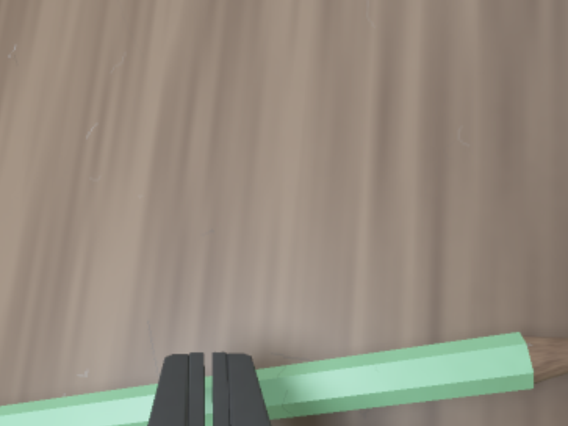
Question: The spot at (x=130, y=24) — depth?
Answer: around 12.4 cm

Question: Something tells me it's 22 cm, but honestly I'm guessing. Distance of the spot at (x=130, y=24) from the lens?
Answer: around 12.4 cm

